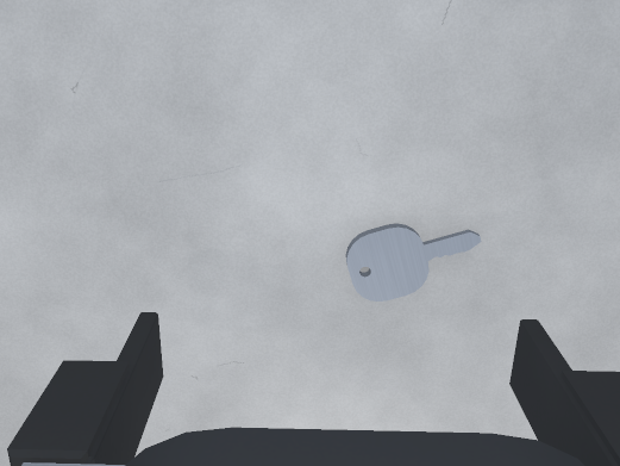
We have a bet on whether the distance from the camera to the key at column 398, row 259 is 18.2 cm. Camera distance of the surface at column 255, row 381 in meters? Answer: 0.232 metres
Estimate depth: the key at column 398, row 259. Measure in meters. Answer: 0.21 metres
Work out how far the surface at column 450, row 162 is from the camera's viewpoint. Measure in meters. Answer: 0.2 metres
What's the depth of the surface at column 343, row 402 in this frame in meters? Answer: 0.238 metres
